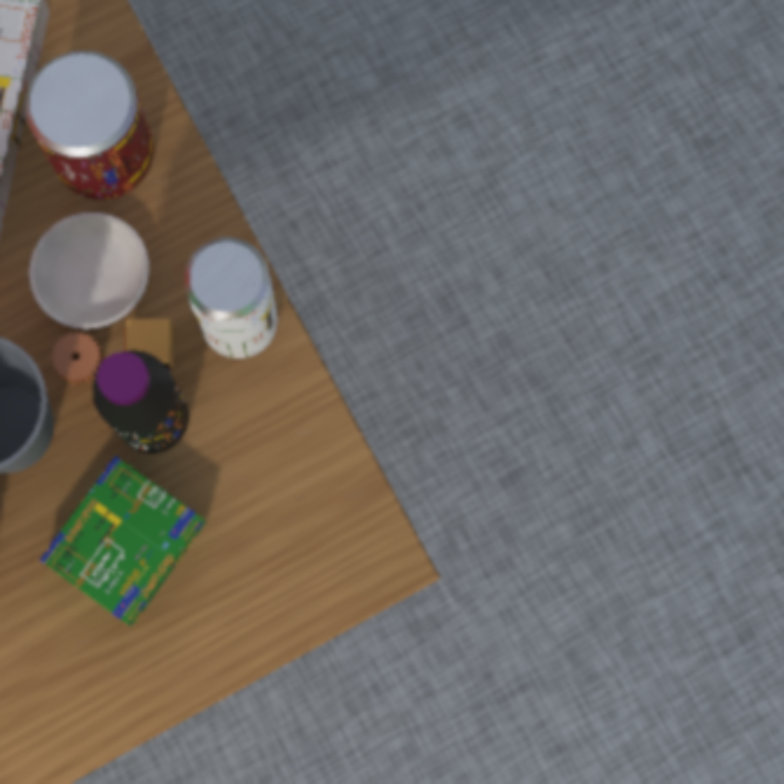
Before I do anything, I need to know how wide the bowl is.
~8.1 cm

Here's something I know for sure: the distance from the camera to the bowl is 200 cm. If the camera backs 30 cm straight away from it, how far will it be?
230 cm

